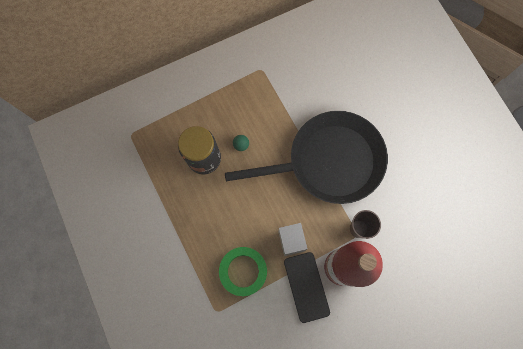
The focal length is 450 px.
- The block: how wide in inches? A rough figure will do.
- 2 inches
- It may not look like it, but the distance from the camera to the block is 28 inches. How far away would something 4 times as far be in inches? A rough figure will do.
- 112 inches
